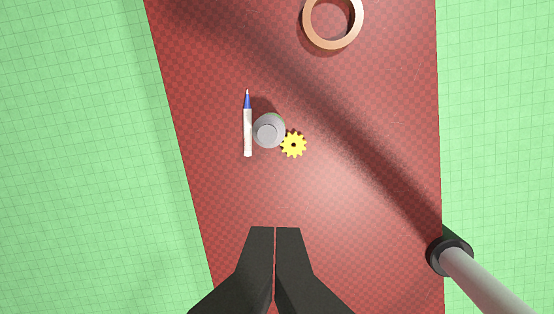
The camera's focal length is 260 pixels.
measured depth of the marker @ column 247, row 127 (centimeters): 49.1
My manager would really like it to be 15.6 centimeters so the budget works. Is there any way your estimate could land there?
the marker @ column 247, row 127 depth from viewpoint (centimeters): 49.1
